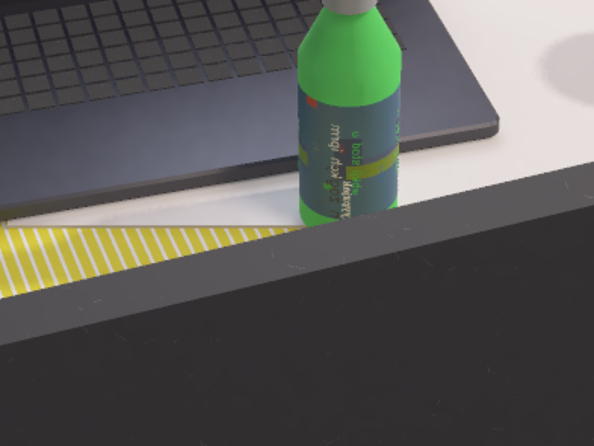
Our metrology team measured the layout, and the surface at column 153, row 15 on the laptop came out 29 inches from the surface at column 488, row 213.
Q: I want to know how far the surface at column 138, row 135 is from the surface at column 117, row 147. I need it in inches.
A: I get 0.7 inches.
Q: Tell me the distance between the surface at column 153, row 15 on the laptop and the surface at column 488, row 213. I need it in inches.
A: 29 inches, going by the figure you gave.
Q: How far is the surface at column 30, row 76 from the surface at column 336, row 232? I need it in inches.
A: I get 27.3 inches.
